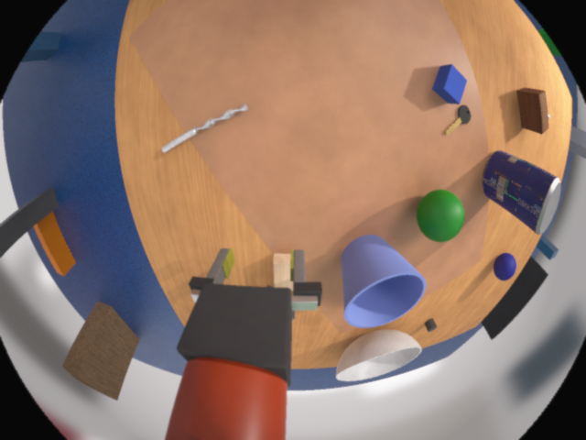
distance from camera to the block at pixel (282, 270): 211 mm
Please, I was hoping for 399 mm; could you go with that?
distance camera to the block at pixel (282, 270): 211 mm
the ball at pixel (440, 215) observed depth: 148 mm
